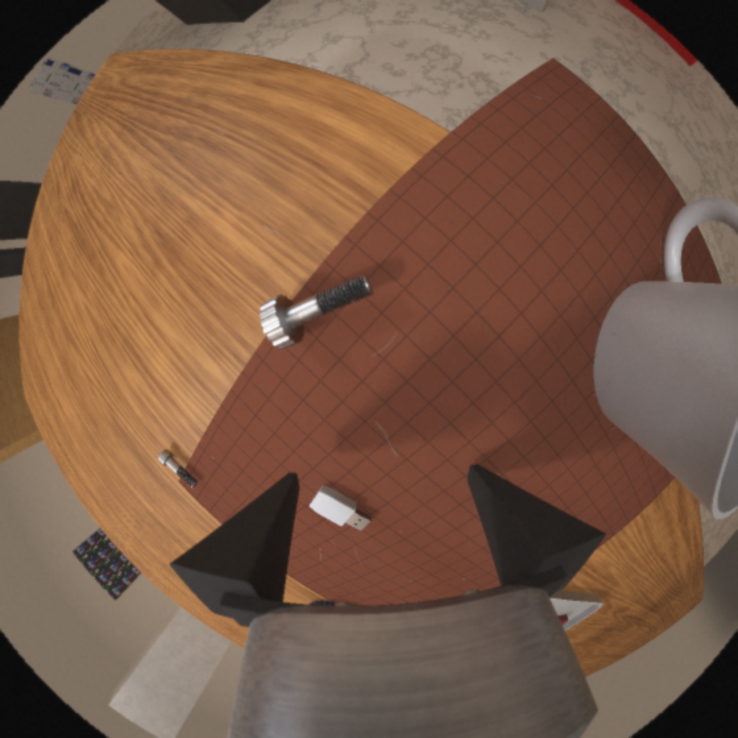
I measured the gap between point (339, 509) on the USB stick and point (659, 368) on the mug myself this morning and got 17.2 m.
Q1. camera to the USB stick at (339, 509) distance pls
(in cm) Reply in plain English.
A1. I'd estimate 15 centimetres.

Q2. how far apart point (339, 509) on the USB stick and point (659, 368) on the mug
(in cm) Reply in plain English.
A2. About 17.2 centimetres, going by the photo. Is 17.2 m a typo?

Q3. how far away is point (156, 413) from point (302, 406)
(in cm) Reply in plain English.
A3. Somewhere around 13.7 centimetres.

